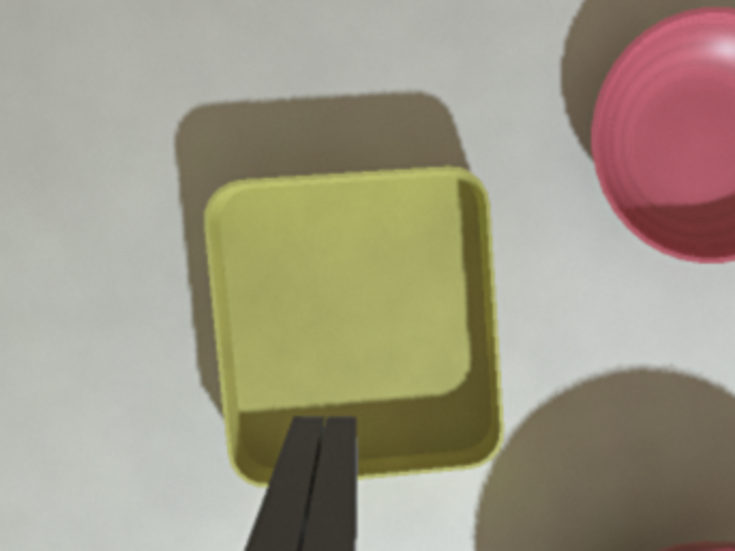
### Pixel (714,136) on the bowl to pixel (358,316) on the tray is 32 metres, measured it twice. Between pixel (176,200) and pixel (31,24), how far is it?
0.115 metres

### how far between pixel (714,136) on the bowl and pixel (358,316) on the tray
That 32 metres doesn't fit this picture. I'd estimate 0.223 metres.

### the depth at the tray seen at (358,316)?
0.406 metres

